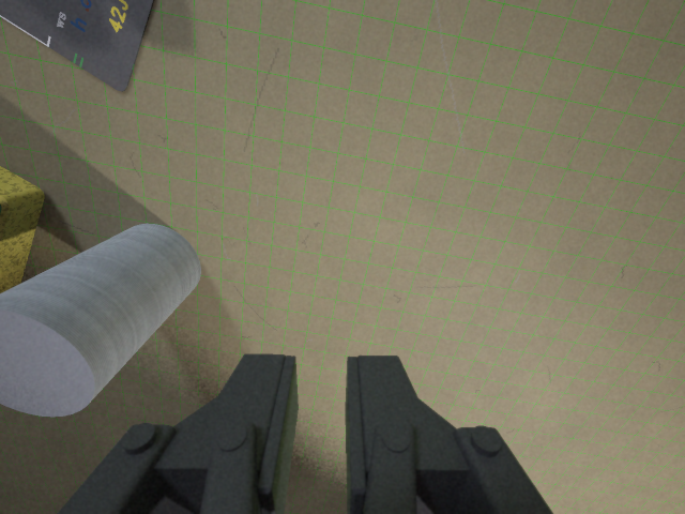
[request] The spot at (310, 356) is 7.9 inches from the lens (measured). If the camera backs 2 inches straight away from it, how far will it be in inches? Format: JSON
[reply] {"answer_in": 9.9}
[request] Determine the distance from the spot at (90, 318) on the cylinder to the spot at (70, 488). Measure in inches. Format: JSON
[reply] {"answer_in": 11.5}
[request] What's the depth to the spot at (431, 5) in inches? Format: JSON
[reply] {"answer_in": 4.8}
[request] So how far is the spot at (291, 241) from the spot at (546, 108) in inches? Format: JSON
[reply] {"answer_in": 5.3}
